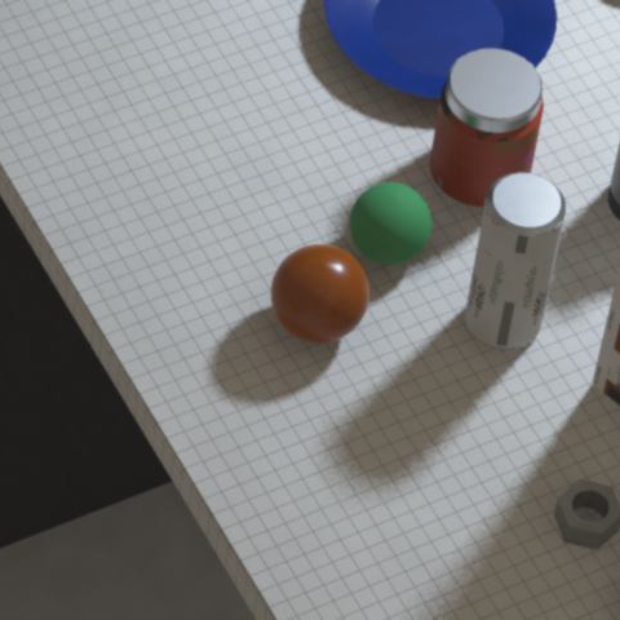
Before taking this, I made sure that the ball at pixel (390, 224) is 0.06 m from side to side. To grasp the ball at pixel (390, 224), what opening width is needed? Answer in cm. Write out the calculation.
Real size ~ 6.0 cm (as stated)
There's nothing to calculate: the width is 6.0 cm.
